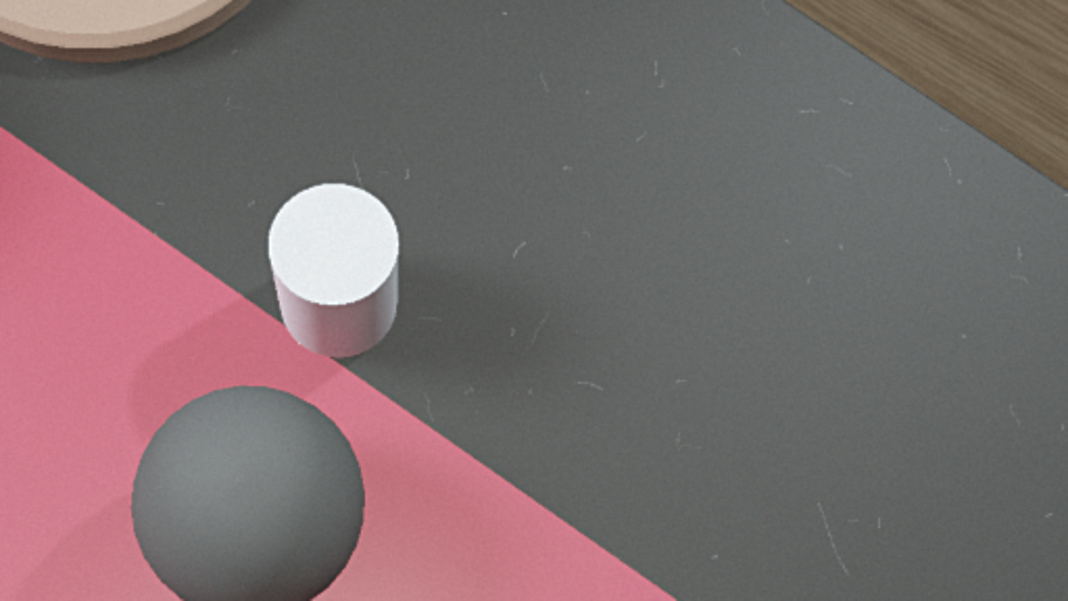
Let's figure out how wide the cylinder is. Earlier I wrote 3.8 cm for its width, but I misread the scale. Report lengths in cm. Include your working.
Depth ≈ 36.1 cm
Edge pixels: (274, 270), (397, 270)
Size in the image = 397 - 274 = 123 px
Focal length ≈ 1460 px
Real size = depth × size in the image / focal length = 36.1 × 123 / 1460 = 3.0 cm
